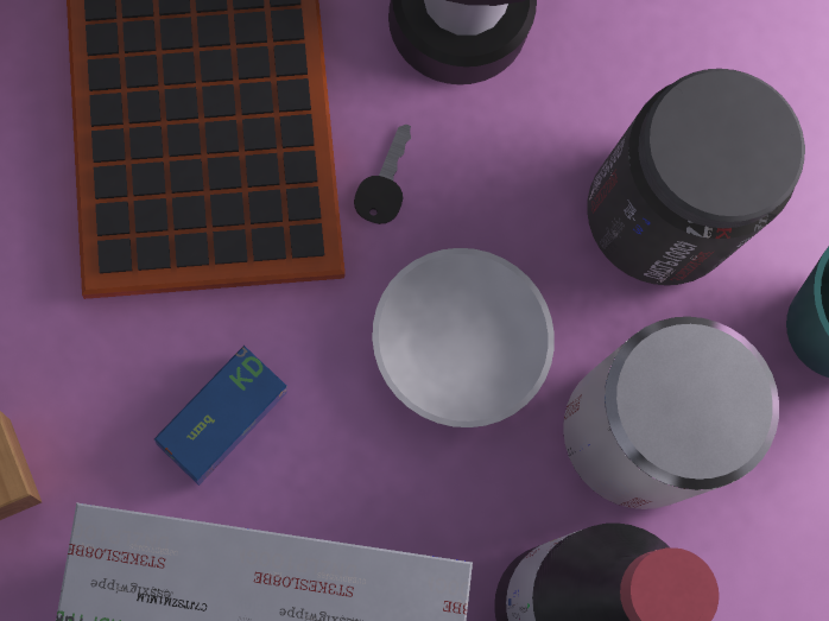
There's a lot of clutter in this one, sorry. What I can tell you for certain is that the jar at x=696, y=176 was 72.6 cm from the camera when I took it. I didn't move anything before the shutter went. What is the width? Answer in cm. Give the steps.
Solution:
Depth: about 72.6 cm (as stated)
Opposite edges: (636, 118), (753, 235)
Apparent span = sqrt((753 - 636)^2 + (235 - 118)^2) = 165 px
Focal length: about 1650 px
Actual span = depth * apparent span / focal length = 72.6 * 165 / 1650 = 7.3 cm
